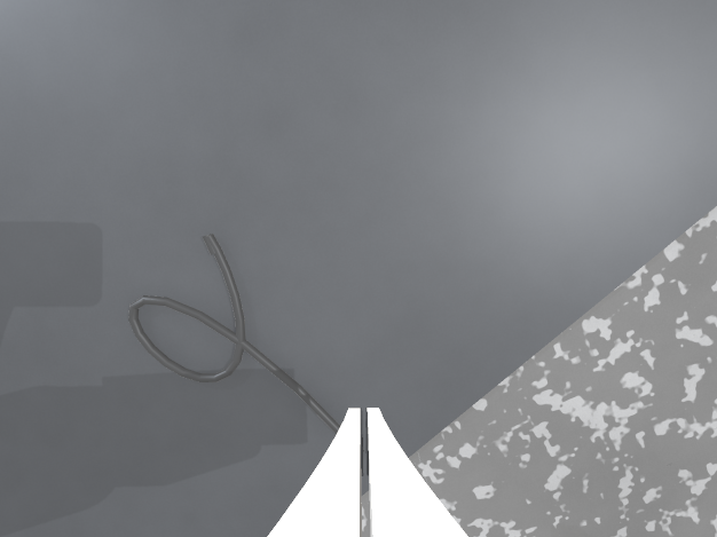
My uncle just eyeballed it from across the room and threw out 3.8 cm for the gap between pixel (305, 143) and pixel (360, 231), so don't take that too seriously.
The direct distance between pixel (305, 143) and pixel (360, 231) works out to 4.4 cm.
